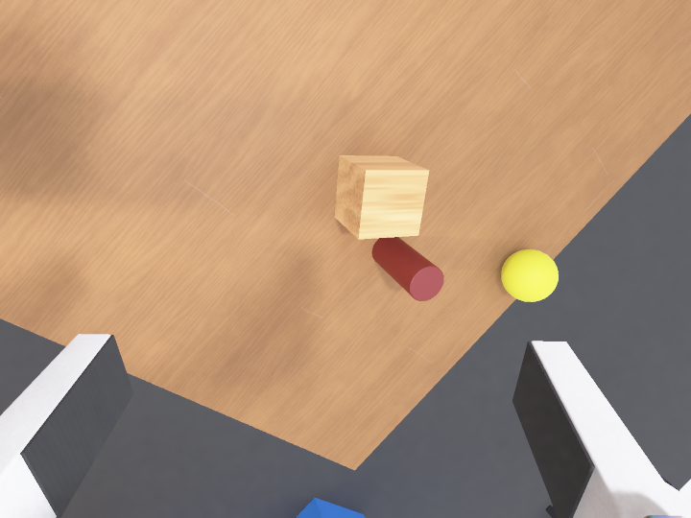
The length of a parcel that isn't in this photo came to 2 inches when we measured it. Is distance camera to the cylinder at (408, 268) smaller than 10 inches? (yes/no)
no
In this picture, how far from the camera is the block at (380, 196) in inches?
13
